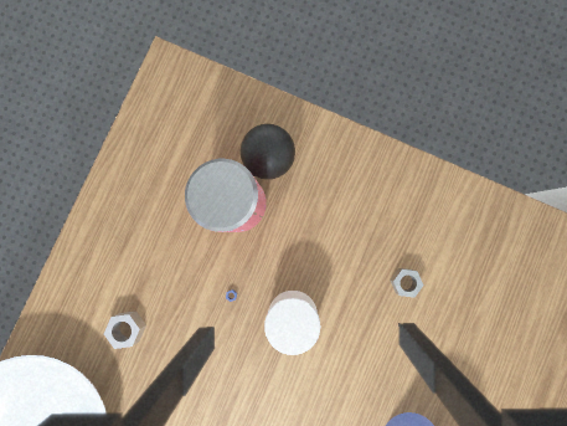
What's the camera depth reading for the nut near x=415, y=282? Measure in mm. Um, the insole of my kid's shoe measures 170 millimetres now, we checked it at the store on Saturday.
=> 445 millimetres
